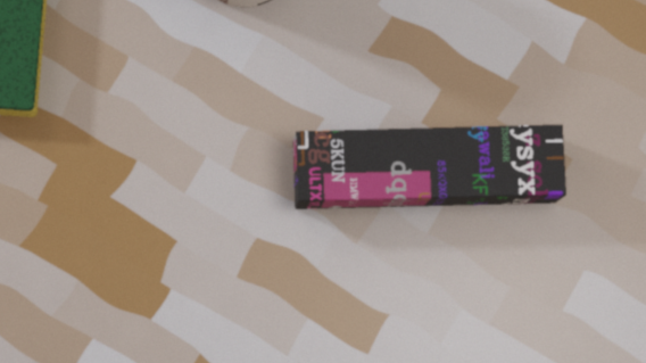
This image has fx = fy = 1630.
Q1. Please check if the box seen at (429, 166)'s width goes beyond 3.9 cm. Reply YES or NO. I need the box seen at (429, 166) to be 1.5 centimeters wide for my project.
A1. YES

